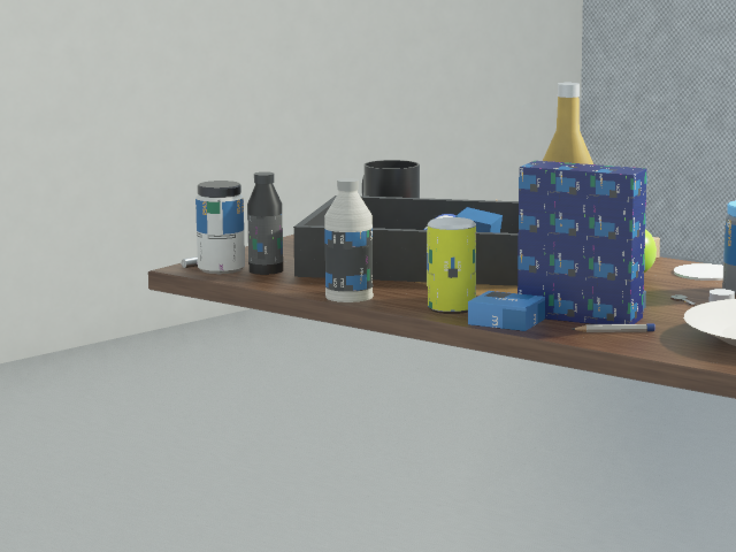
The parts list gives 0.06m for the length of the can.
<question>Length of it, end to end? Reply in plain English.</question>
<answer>0.06m.</answer>
